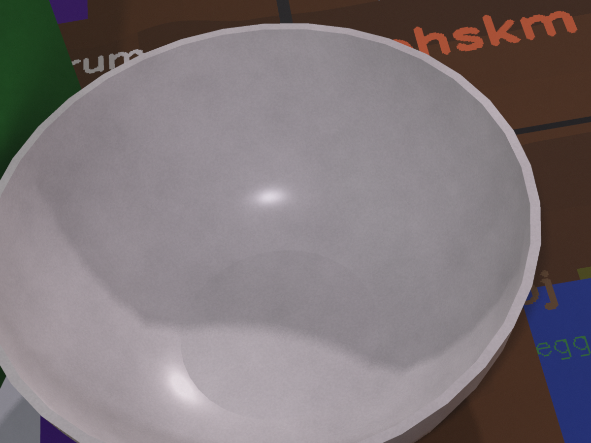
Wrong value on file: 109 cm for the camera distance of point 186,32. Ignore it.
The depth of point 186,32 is 51 cm.
